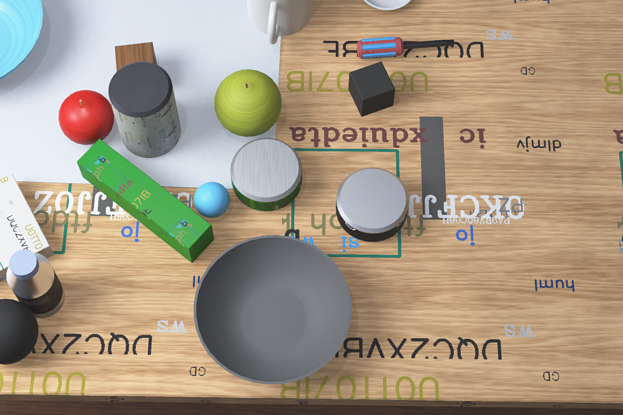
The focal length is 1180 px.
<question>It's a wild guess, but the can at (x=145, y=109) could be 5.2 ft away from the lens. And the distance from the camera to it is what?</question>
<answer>4.4 ft</answer>
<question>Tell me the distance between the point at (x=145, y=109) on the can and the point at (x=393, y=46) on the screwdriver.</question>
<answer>1.1 ft</answer>
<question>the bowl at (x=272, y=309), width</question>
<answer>0.6 ft</answer>
